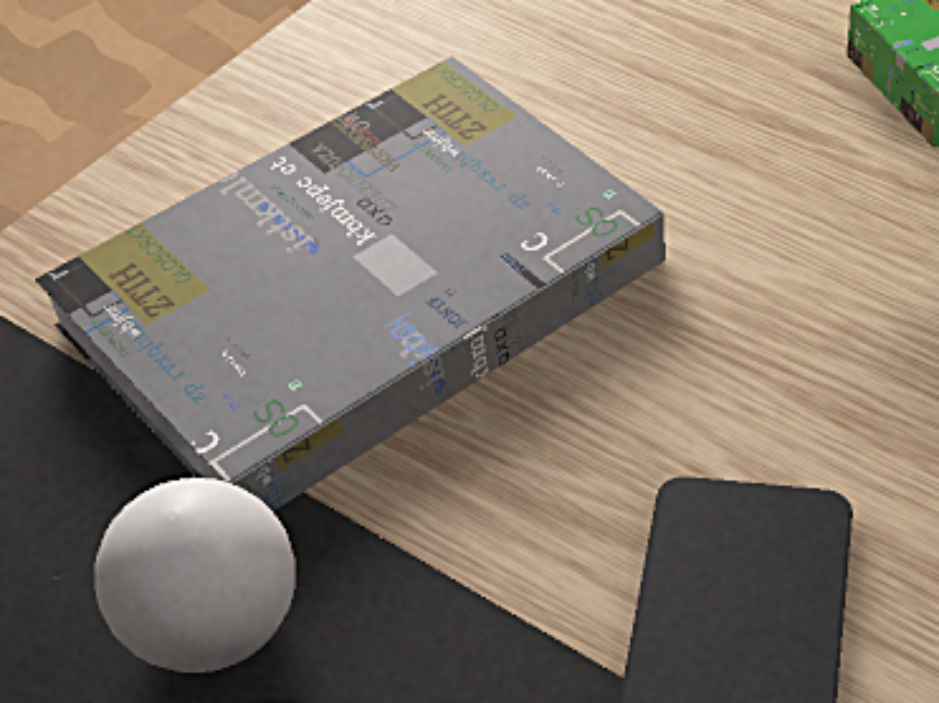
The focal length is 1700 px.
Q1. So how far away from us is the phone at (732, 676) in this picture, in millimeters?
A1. approximately 564 mm

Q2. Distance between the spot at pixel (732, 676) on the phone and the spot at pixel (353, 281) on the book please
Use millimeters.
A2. approximately 224 mm

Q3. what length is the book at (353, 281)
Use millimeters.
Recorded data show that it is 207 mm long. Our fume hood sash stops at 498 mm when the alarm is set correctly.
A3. 207 mm

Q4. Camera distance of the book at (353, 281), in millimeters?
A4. approximately 663 mm

